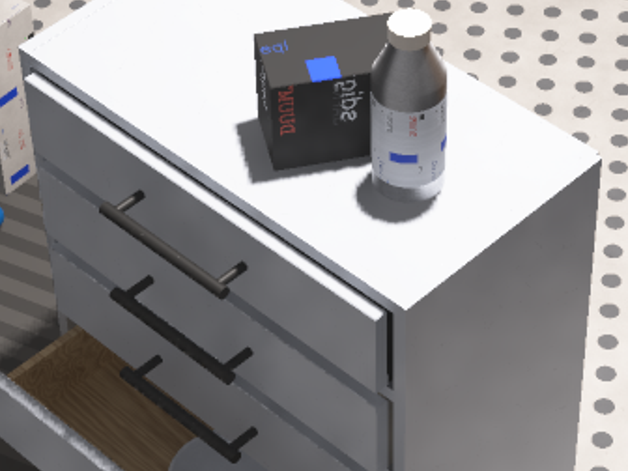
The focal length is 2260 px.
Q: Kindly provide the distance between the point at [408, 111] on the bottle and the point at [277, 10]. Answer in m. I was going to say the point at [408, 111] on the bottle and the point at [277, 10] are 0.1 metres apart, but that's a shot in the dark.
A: Around 0.26 metres.
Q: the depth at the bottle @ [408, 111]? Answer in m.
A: Around 1.59 metres.
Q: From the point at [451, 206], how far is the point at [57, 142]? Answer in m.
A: Around 0.34 metres.
